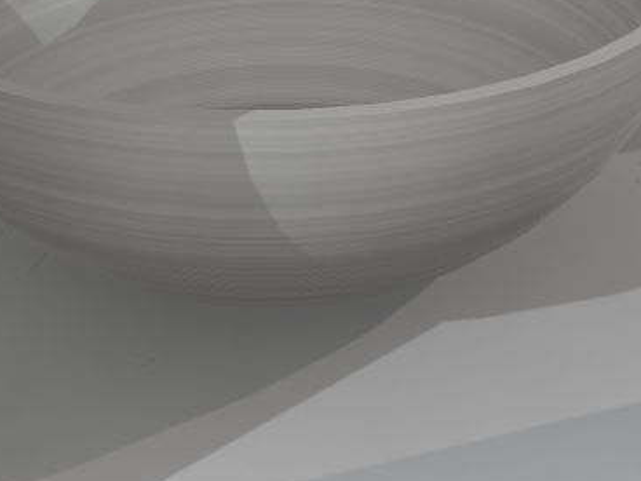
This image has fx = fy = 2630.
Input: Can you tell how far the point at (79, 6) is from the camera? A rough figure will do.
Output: 40 cm
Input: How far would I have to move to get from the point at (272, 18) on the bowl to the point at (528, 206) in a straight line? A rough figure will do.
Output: 9 cm
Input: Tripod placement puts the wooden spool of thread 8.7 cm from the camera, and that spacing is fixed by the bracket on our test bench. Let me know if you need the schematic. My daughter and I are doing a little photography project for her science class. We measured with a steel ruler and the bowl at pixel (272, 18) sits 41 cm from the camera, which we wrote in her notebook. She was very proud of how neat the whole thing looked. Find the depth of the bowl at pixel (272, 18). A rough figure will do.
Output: 41 cm
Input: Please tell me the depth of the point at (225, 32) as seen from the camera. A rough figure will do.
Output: 41 cm
